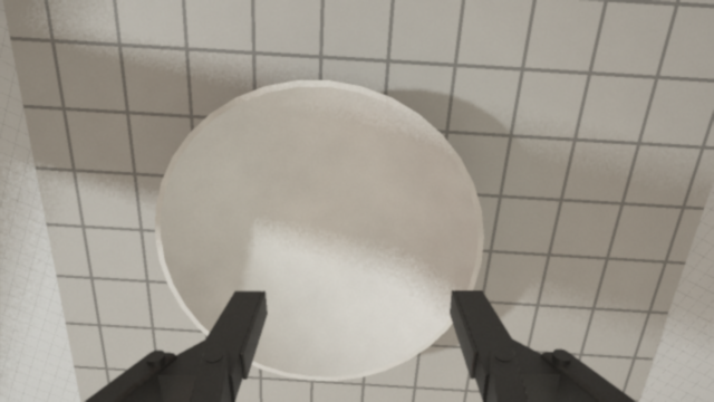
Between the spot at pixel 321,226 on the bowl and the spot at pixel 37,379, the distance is 25.2 centimetres.
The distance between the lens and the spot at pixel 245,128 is 23.9 centimetres.
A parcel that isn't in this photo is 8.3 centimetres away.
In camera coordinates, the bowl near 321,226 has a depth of 27.9 centimetres.
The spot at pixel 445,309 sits 25.8 centimetres from the camera.
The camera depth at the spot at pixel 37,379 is 33.3 centimetres.
